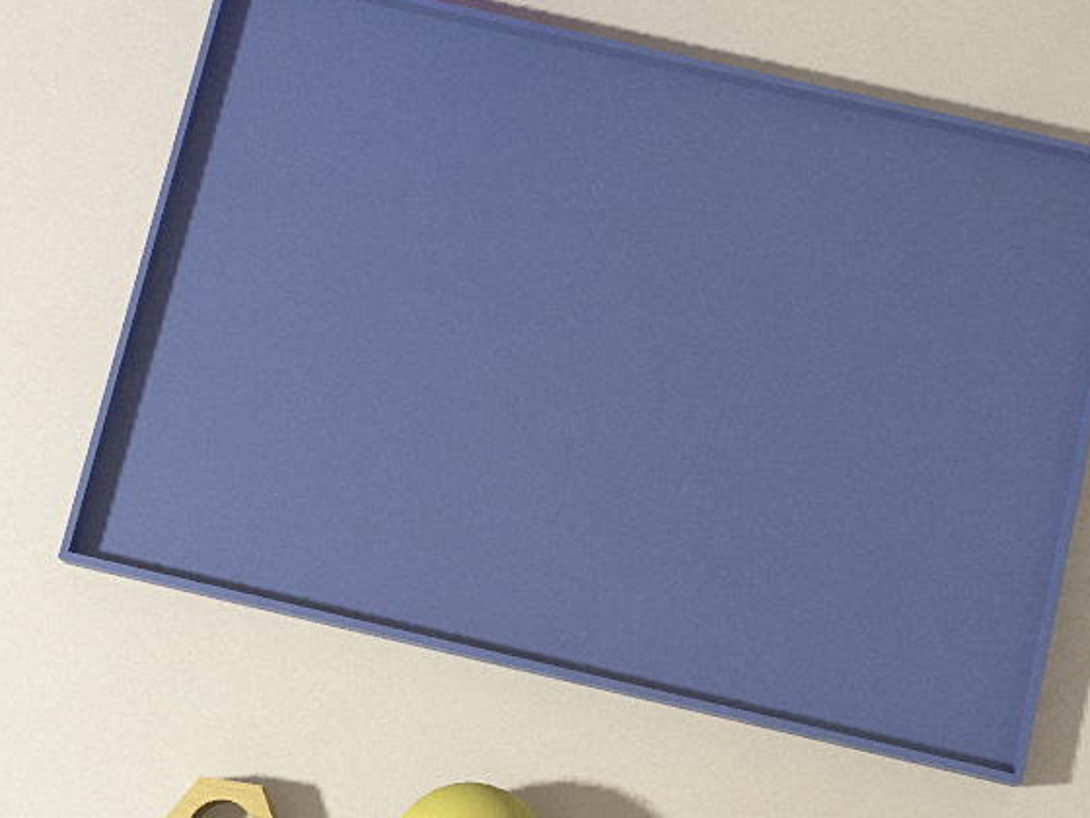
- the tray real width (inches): 6.3
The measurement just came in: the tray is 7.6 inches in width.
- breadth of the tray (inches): 7.6
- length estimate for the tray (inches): 11.3
